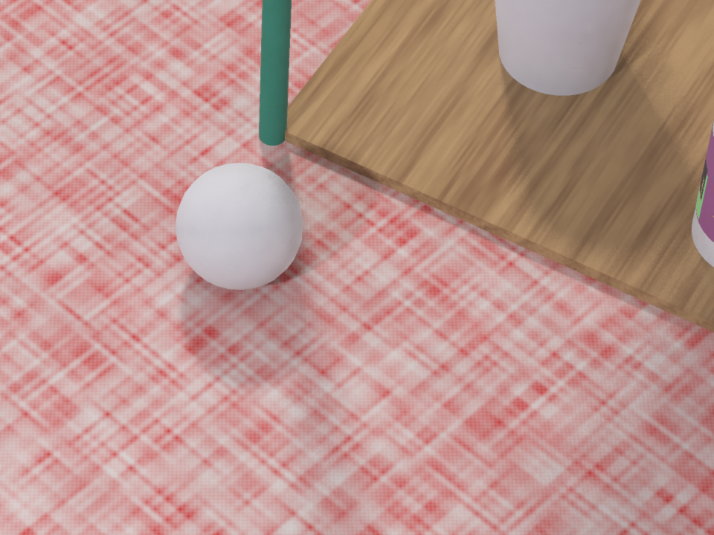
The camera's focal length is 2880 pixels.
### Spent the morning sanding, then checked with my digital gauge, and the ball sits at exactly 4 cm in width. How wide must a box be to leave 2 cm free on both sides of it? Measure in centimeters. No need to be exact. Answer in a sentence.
Going by the figure you gave, it's 8 cm.

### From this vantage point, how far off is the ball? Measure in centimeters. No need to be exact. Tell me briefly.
Depth: 90 cm.

